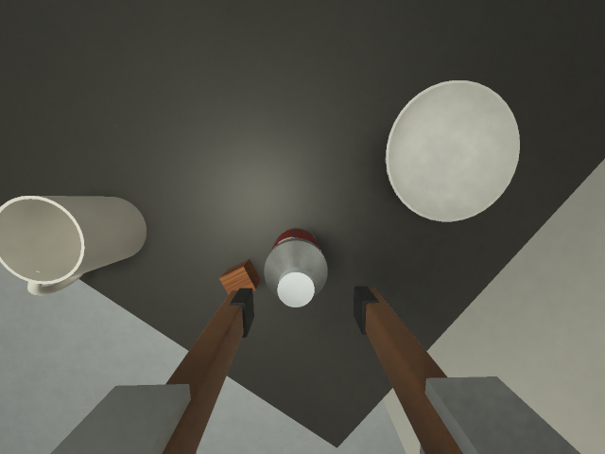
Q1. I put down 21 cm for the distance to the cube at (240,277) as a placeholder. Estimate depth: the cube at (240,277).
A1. 27.3 cm

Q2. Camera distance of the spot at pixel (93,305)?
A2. 101.9 cm

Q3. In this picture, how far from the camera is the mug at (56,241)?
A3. 25.9 cm

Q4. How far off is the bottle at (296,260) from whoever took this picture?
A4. 18.9 cm

